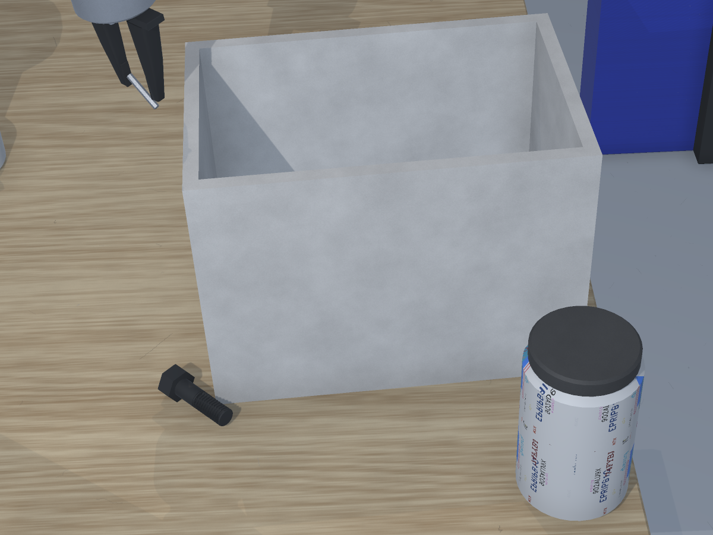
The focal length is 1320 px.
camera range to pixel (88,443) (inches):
41.2
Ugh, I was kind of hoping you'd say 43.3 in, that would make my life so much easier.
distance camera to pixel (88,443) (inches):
41.2
